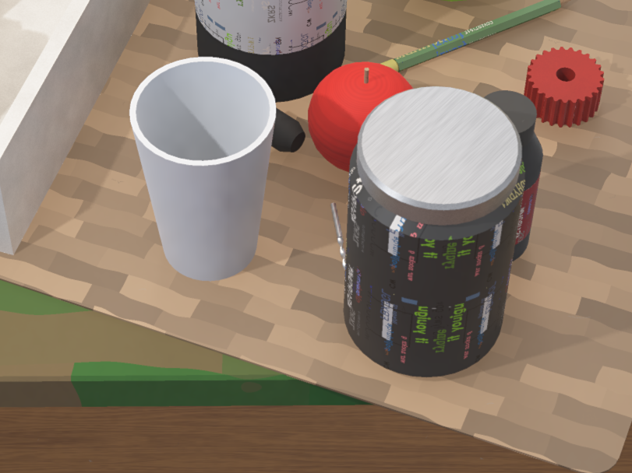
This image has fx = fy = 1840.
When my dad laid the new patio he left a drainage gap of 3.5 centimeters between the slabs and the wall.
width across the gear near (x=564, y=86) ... 4.3 centimeters.
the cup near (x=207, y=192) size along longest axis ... 12 centimeters.
